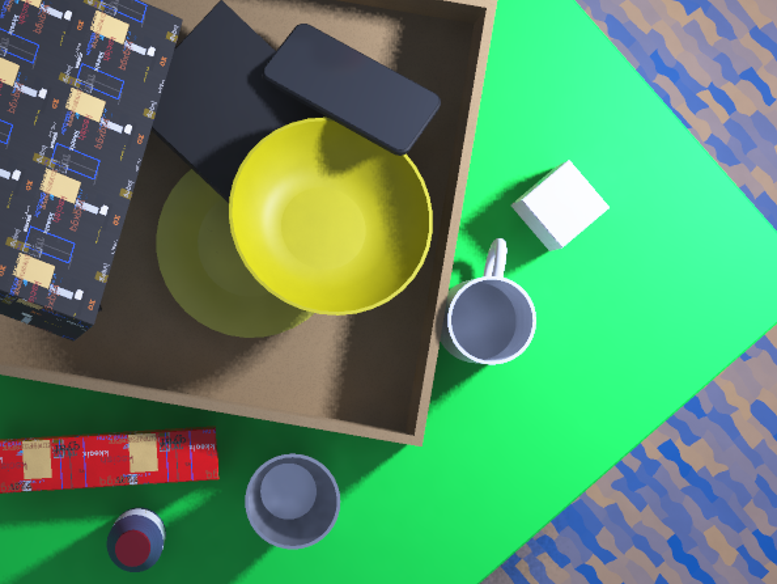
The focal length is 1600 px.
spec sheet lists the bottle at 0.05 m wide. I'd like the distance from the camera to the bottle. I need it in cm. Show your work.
True span = 5.0 cm (your figure)
Endpoints: (113, 527), (161, 551)
Apparent span = √((161 - 113)² + (551 - 527)²) = 54 px
Depth = focal length · true span / apparent span = 1600 · 5.0 / 54 = 148.1 cm
